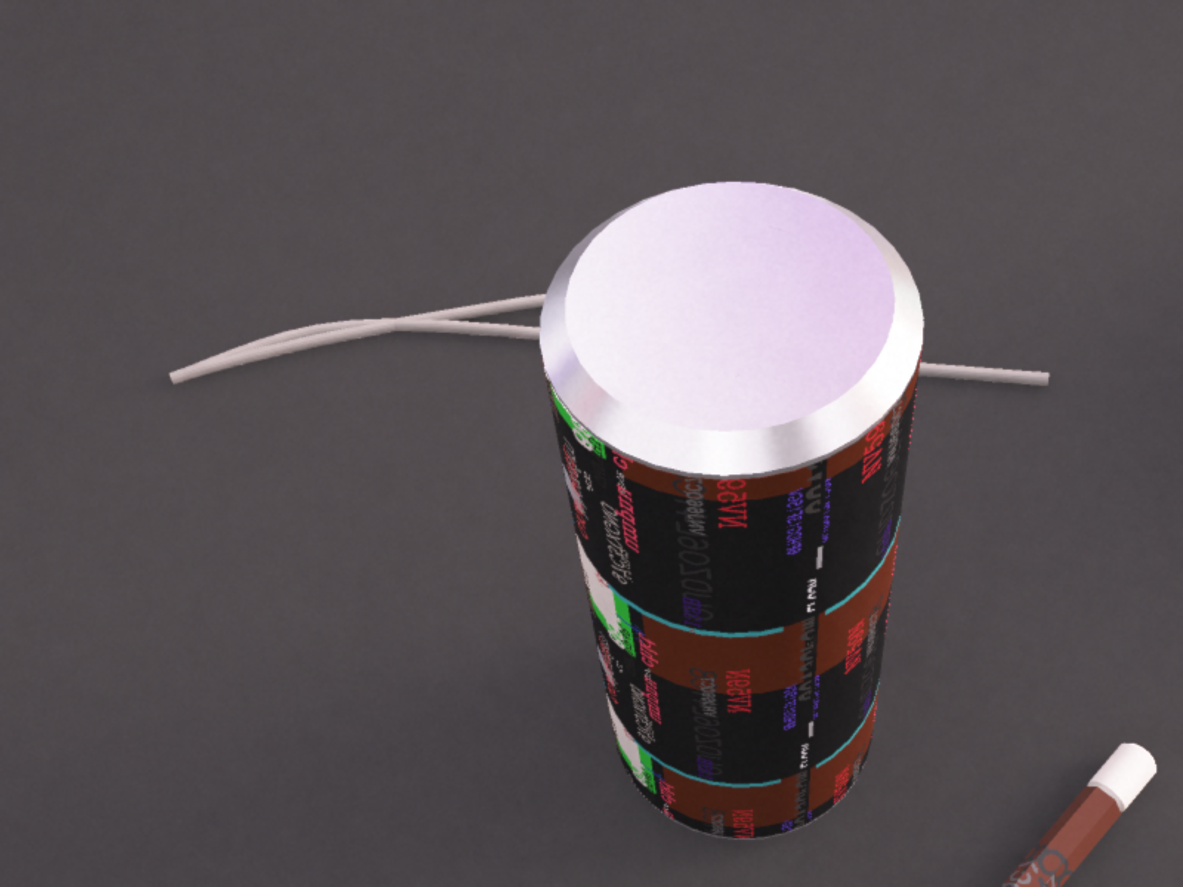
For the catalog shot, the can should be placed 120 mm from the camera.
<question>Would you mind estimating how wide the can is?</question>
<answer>51 mm</answer>
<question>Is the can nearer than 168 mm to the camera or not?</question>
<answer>no</answer>
